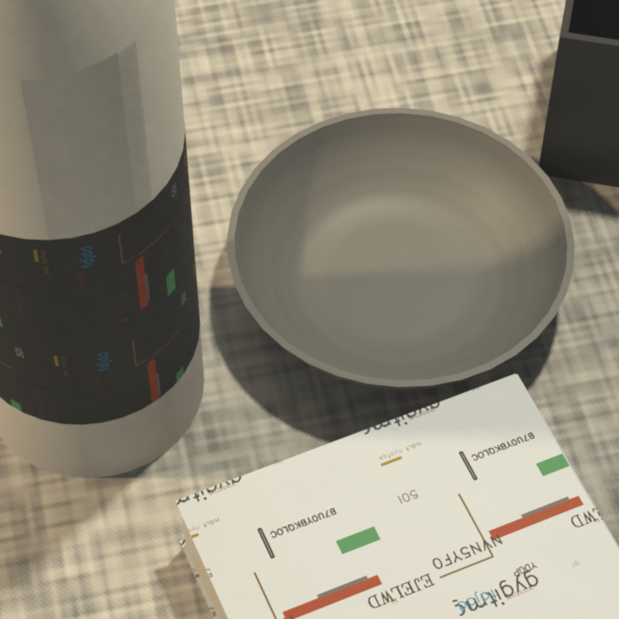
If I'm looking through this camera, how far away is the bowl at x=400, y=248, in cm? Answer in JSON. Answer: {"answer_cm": 80.9}
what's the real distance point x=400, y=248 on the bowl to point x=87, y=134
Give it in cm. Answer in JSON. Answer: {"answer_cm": 24.9}
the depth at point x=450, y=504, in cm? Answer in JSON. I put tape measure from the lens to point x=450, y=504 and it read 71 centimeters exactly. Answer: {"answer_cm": 71}
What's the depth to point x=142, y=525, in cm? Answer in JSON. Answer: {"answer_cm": 74.2}
